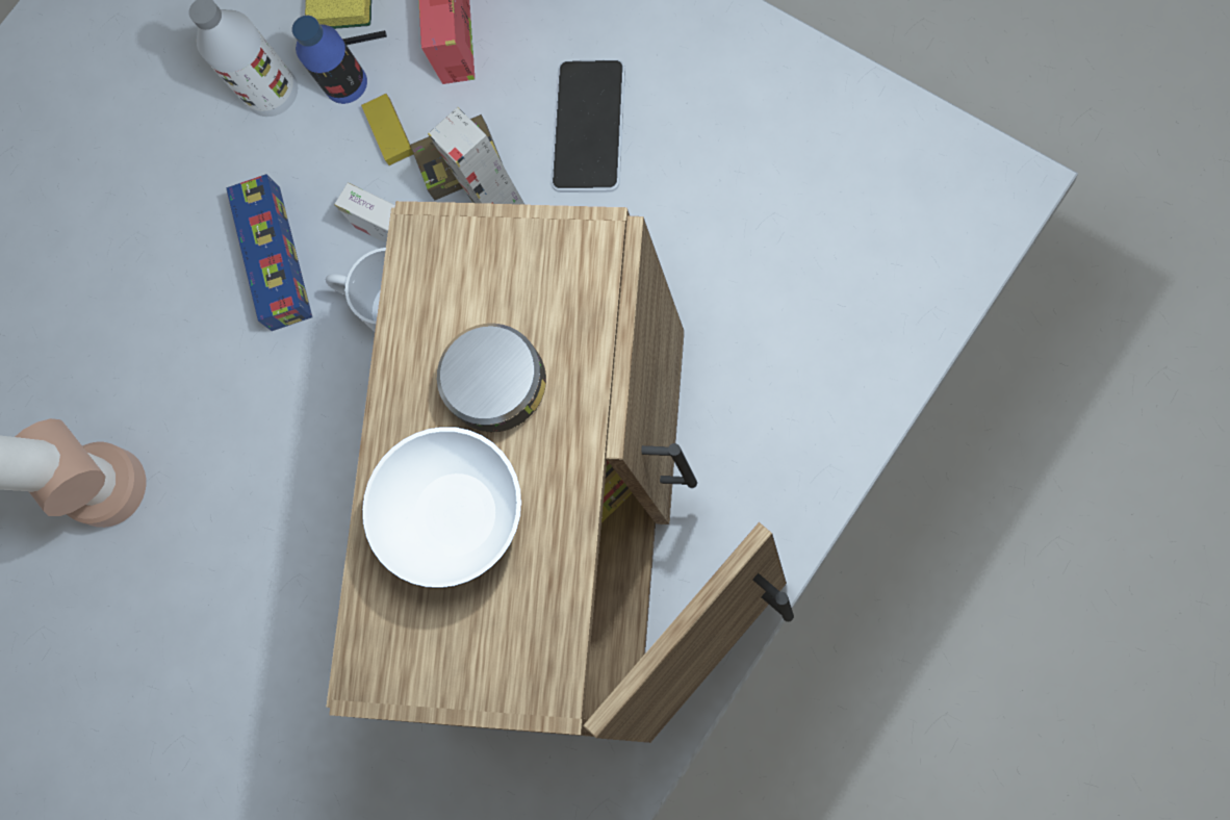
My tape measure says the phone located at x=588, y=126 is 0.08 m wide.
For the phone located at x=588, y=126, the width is 0.08 m.
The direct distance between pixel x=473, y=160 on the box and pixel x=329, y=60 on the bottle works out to 0.27 m.
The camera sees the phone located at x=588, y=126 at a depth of 1.66 m.
